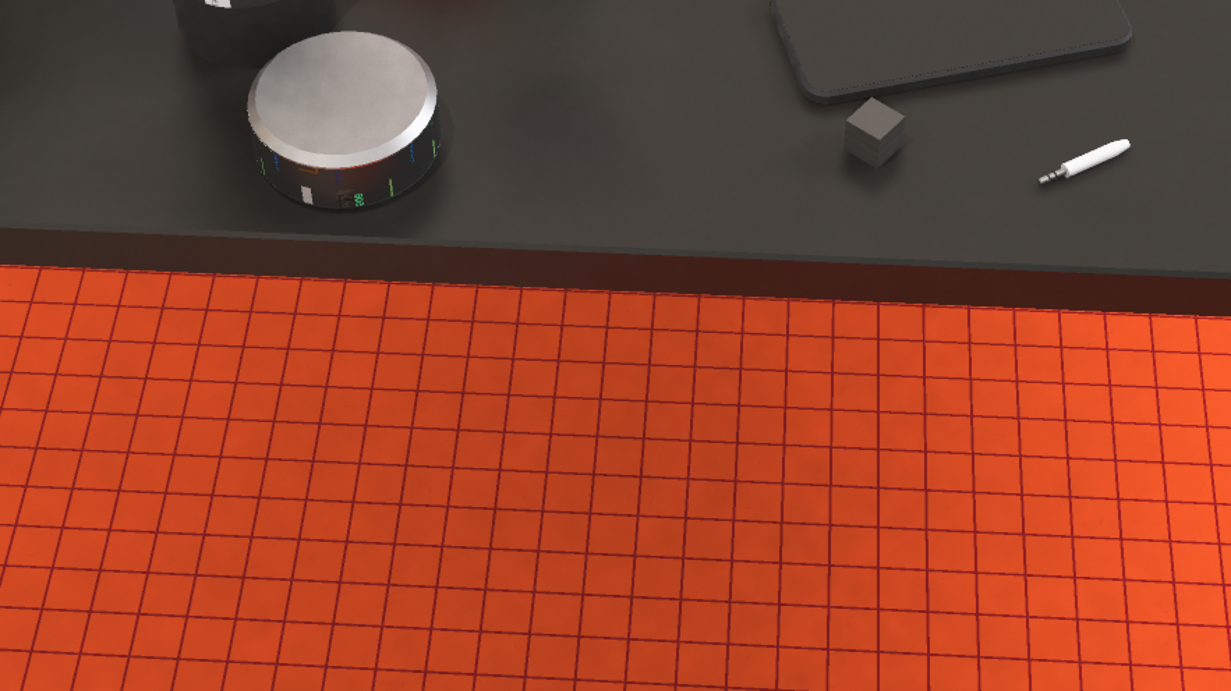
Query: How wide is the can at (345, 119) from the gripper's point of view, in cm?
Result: 8.4 cm.
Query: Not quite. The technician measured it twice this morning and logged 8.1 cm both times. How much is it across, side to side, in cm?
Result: 8.1 cm.
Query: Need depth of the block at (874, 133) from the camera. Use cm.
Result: 111.9 cm.
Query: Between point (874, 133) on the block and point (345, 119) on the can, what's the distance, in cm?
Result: 22.8 cm.
